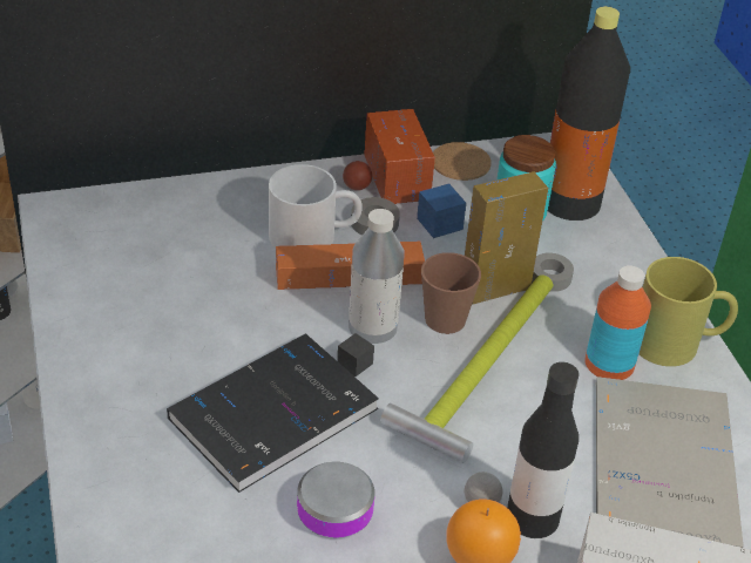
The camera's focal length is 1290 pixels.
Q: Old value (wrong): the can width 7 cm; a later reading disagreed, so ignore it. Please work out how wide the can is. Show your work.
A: Depth ≈ 140.2 cm
Edge pixels: (297, 500), (373, 500)
Size in the image = 373 − 297 = 76 px
True size = depth × size in the image / focal length = 140.2 × 76 / 1290 = 8.3 cm
